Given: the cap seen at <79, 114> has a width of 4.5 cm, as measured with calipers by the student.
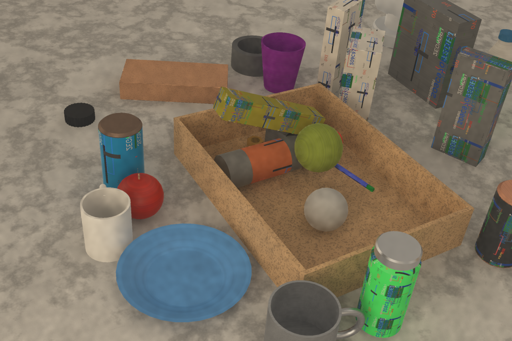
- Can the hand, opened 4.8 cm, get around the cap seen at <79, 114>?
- yes
